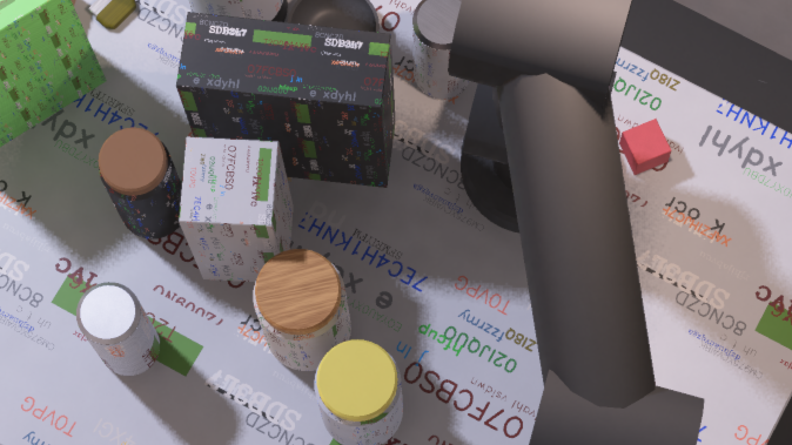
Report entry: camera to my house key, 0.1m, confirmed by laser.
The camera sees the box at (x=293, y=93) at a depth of 1.66m.
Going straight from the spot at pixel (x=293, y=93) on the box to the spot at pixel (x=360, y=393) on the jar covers 0.25m.
